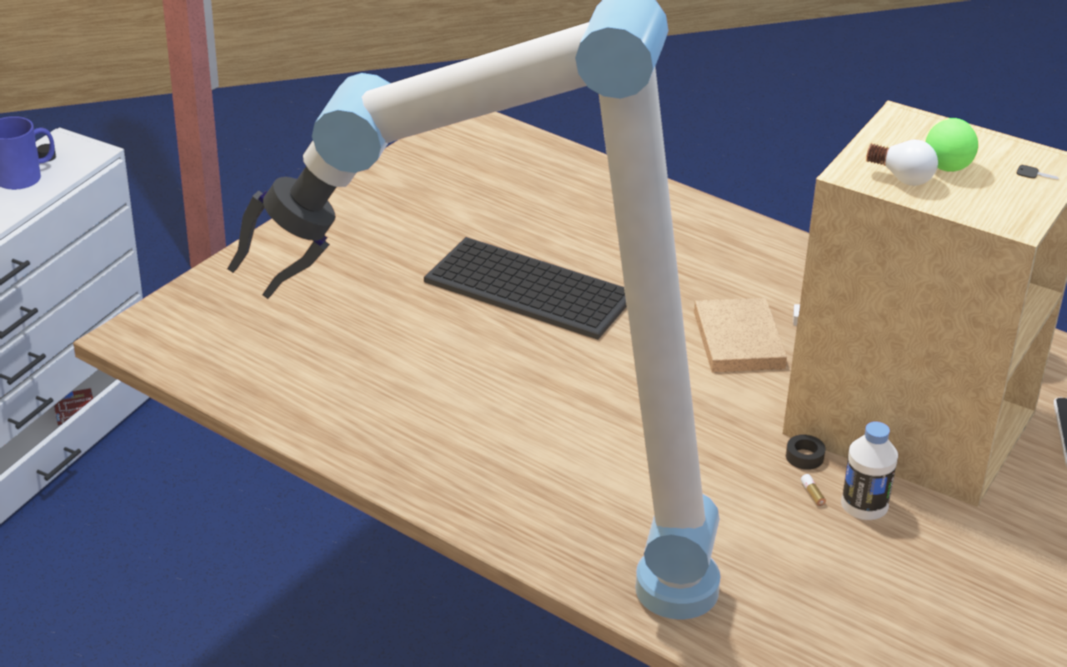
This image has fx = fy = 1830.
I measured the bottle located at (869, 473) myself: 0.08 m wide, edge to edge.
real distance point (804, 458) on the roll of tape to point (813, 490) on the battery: 0.08 m
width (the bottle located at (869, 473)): 0.08 m
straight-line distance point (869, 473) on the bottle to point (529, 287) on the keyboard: 0.88 m
